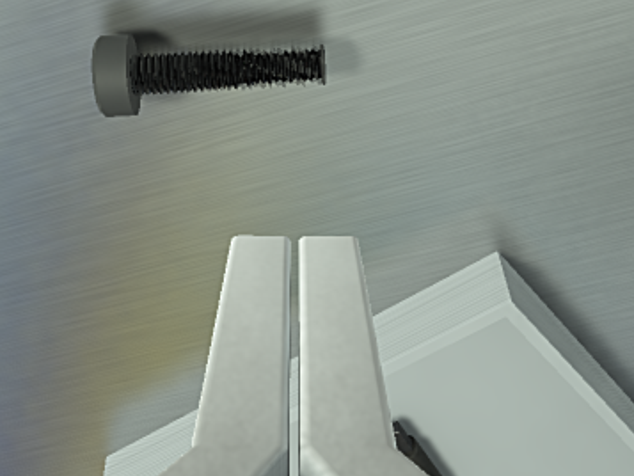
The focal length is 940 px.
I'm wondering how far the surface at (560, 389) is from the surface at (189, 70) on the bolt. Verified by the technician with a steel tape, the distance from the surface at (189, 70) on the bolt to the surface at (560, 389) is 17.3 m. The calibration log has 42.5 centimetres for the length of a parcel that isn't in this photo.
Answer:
It looks closer to 17.3 centimetres, so I'd double-check that 17.3 m.
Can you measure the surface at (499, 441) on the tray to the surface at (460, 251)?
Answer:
Somewhere around 9.2 centimetres.
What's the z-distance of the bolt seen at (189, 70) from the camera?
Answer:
21.3 centimetres, roughly.
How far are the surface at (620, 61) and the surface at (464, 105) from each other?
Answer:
About 3.9 centimetres.
